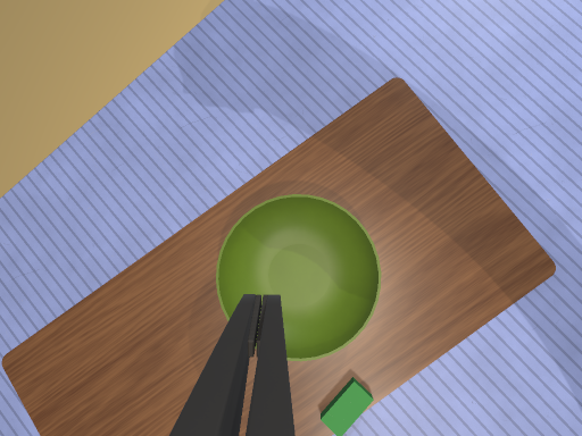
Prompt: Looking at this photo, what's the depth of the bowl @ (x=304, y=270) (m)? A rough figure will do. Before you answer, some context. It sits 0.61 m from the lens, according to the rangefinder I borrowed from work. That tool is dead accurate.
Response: 0.61

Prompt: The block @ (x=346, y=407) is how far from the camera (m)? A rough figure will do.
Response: 0.56

